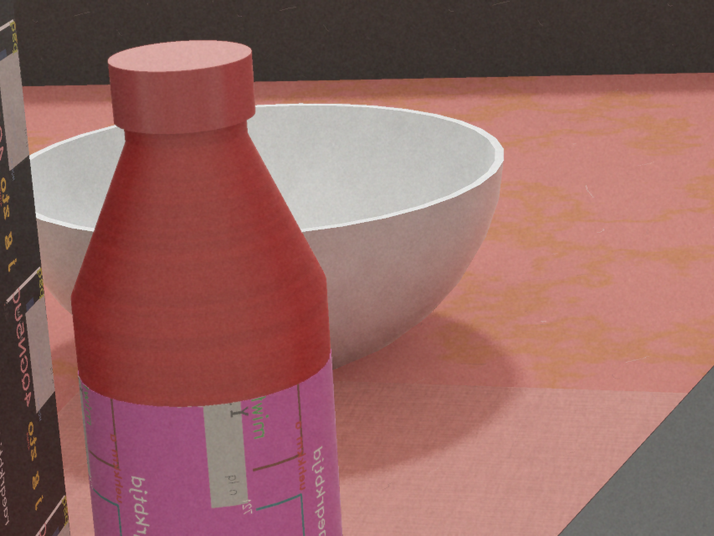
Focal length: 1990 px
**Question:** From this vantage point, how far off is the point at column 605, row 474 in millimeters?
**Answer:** 608 mm.

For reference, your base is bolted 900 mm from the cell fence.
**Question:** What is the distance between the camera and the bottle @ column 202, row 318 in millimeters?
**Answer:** 405 mm.

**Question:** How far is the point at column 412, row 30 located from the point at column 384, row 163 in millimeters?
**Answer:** 370 mm.

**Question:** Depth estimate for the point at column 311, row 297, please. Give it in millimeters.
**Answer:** 419 mm.

